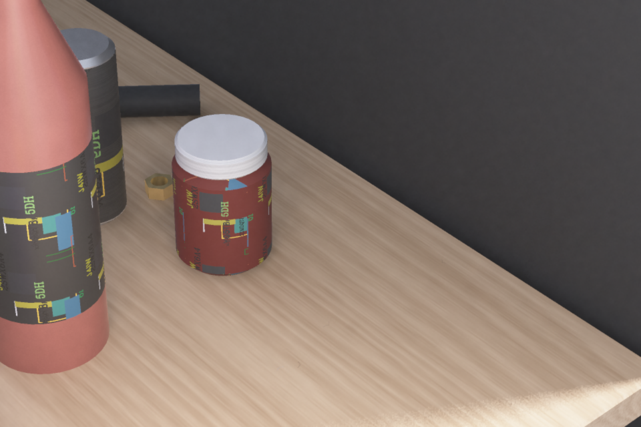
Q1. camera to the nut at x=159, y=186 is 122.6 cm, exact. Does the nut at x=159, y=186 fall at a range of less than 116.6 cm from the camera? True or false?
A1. False.

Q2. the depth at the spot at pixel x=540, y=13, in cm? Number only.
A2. 104.6

